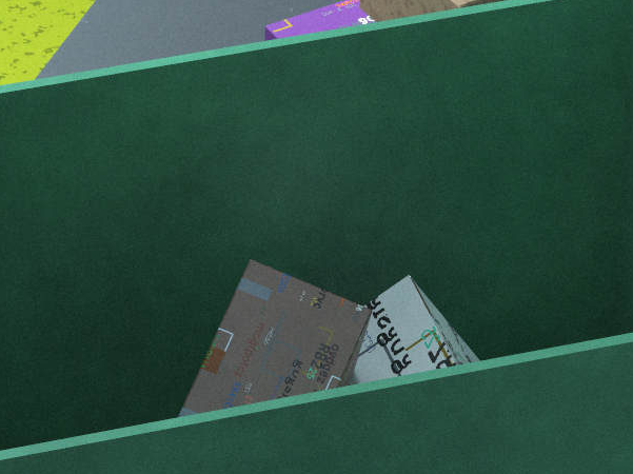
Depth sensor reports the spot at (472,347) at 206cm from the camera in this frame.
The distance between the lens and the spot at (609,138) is 202cm.
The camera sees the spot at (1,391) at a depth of 200cm.
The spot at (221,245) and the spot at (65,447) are 26cm apart.
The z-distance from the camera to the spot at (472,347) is 206cm.
